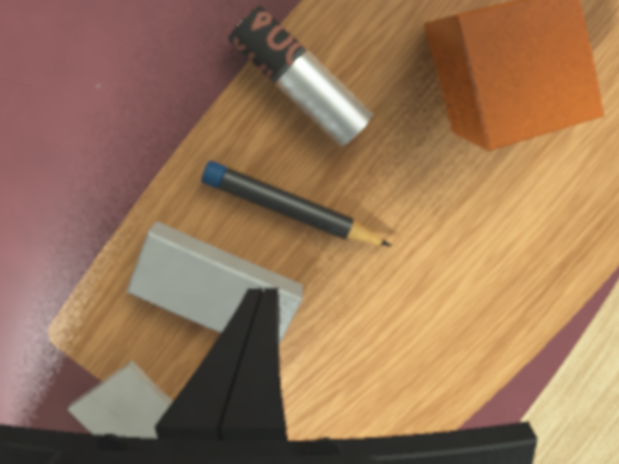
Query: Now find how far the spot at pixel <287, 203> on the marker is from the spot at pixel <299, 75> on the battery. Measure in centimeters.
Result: 6
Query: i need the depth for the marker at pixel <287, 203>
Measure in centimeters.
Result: 25
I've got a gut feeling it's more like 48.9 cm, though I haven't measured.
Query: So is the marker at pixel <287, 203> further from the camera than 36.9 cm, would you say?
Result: No.
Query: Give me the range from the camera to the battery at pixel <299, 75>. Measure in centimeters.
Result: 22.2
